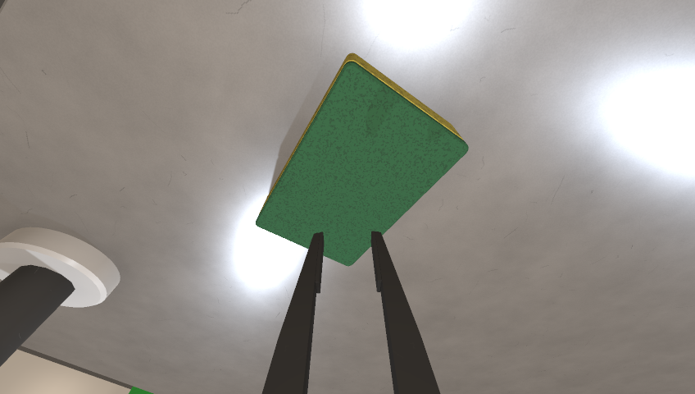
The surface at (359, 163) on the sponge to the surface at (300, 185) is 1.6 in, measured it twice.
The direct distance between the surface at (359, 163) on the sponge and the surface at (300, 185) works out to 1.6 in.
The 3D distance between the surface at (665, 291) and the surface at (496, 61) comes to 12.7 in.
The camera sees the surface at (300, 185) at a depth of 6.5 in.
